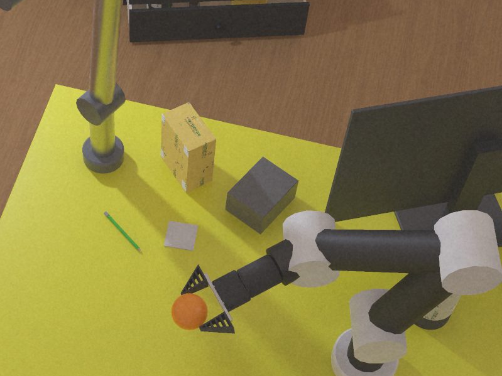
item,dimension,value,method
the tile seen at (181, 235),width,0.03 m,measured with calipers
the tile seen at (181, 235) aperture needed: 0.03 m.
